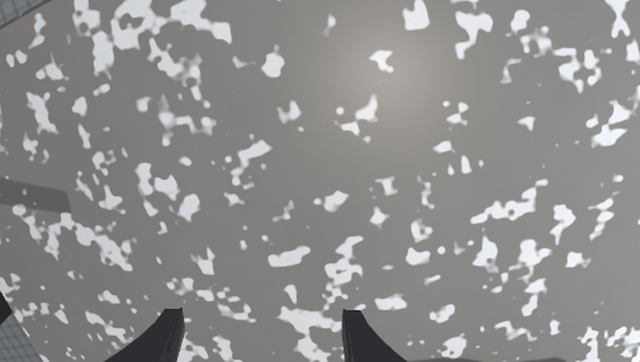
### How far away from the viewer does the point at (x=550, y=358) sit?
20.3 cm

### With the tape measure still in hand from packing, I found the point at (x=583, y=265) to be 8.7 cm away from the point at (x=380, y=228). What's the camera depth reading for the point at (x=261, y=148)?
17.8 cm

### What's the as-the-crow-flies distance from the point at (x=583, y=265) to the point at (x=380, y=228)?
8.7 cm

